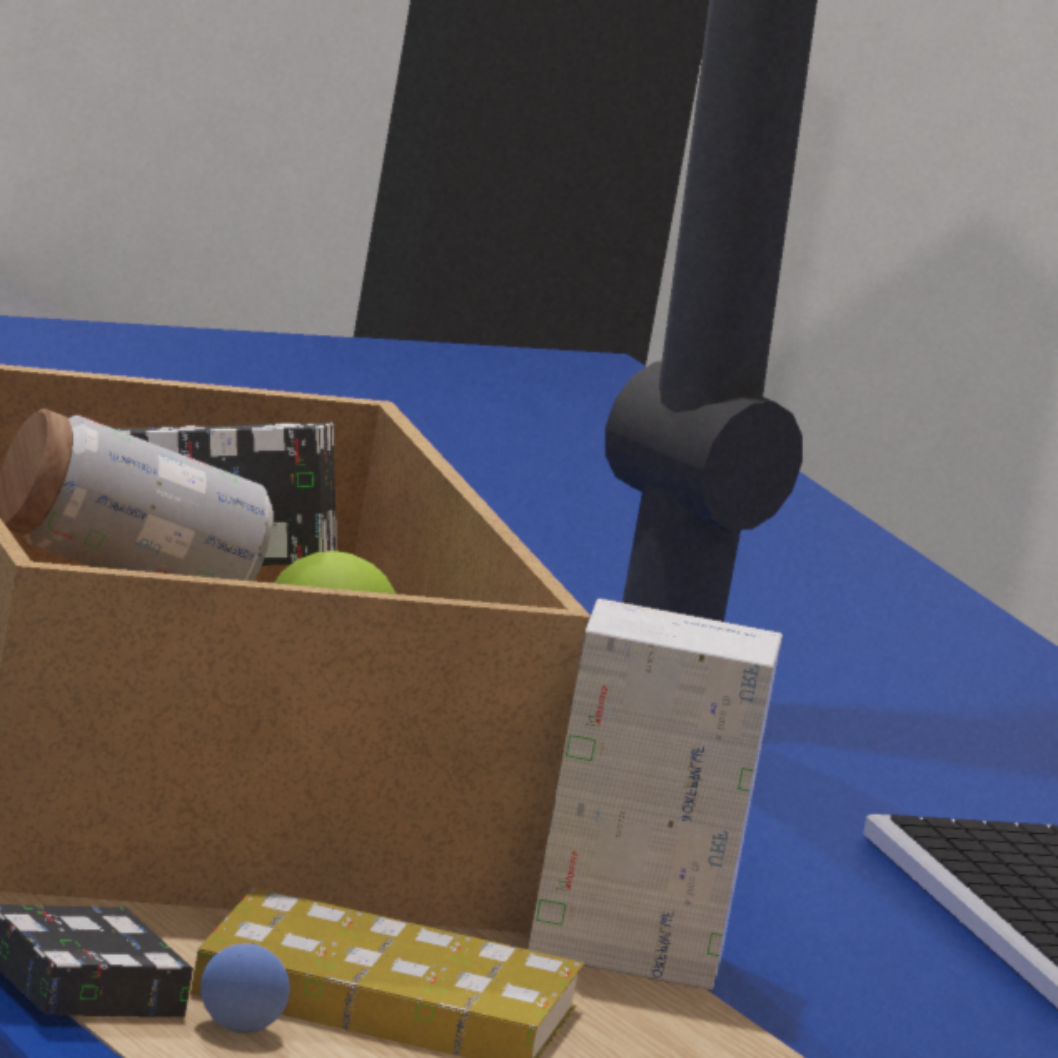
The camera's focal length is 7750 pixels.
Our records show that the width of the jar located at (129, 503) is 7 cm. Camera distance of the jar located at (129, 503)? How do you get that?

True size = 7.0 cm, as given
Edges: (112, 567), (157, 446)
Size in pixels = √((157 − 112)² + (567 − 446)²) = 129 px
Distance from the camera = focal length × true size ÷ size in pixels = 7750 × 7.0 ÷ 129 = 420.5 cm
